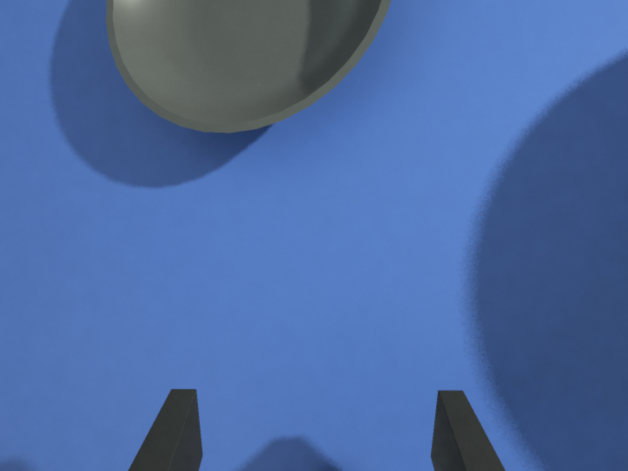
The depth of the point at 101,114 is 8.1 inches.
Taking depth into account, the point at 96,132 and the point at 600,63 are 7.2 inches apart.
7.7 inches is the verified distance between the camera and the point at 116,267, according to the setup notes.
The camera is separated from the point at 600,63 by 6.1 inches.
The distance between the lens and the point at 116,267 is 7.7 inches.
